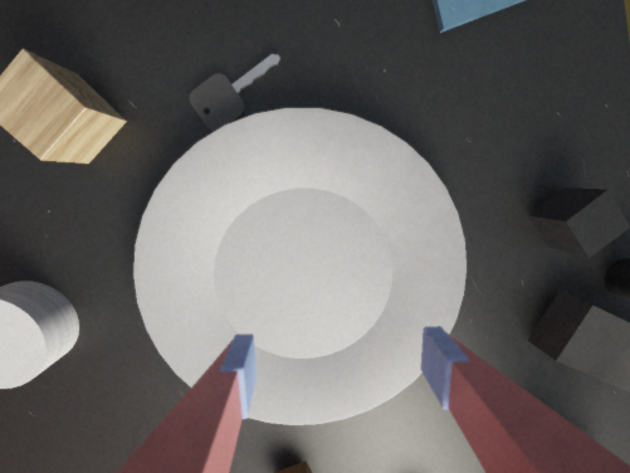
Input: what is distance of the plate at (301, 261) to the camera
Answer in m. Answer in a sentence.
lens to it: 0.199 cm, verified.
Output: I think there's been a mix-up: it looks like 0.199 metres, not 0.199 cm.
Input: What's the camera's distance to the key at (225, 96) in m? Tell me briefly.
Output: About 0.177 metres from the camera.
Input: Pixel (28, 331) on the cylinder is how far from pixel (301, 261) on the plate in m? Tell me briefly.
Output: Somewhere around 0.167 metres.
